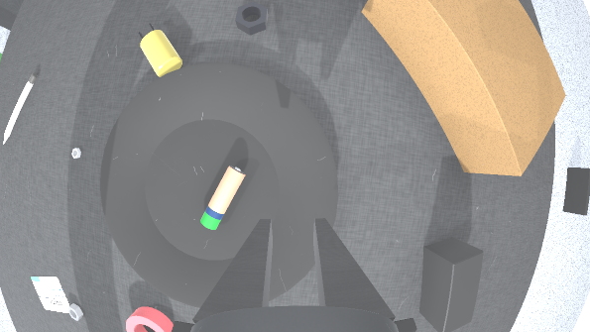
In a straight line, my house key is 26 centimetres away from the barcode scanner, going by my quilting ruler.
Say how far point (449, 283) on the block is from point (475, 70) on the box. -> About 16.7 centimetres apart.
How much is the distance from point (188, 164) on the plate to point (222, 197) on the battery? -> Estimated: 4.3 centimetres.
